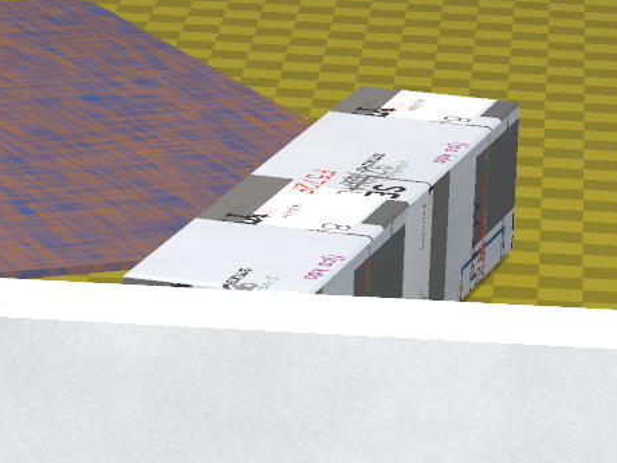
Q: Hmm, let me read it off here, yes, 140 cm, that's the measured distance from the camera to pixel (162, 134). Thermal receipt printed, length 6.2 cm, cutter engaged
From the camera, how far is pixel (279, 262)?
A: 111.8 cm
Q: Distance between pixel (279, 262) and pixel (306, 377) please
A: 37.5 cm
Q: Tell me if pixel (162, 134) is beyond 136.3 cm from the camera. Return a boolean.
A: True
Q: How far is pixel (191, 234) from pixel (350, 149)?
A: 9.5 cm
